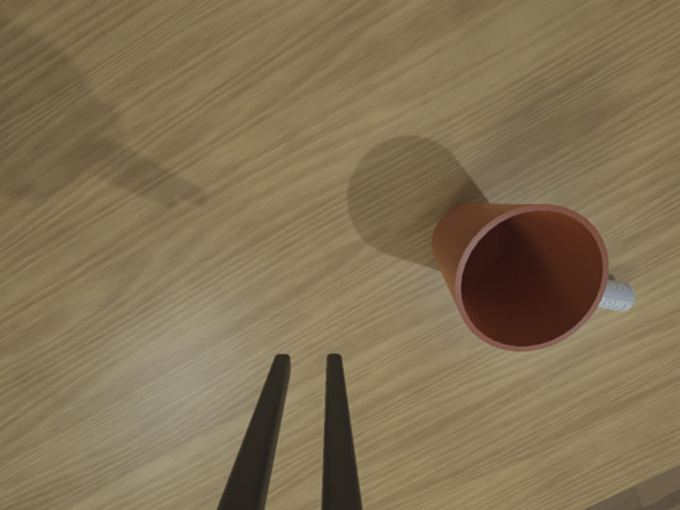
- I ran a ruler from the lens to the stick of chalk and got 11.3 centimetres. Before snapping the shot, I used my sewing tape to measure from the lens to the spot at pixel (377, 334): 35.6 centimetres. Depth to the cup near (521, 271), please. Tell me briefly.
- The depth is 30.6 centimetres.
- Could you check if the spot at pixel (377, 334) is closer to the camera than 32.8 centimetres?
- No.
